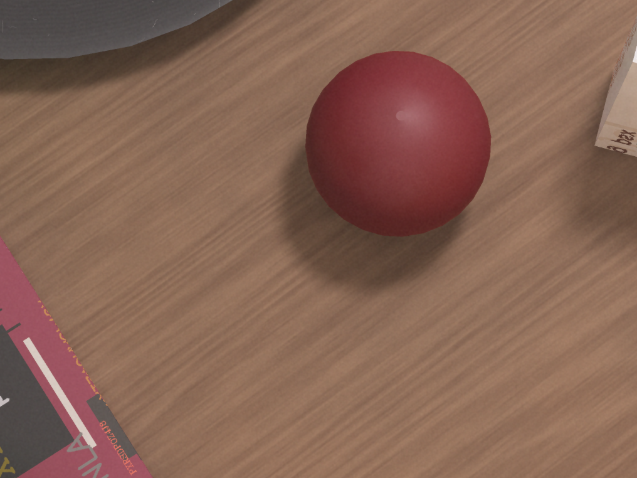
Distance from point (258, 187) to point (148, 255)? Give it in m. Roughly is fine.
0.04m
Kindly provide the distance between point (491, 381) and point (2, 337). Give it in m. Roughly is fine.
0.15m
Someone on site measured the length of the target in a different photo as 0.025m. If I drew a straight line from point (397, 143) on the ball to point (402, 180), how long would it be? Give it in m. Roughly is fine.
0.01m
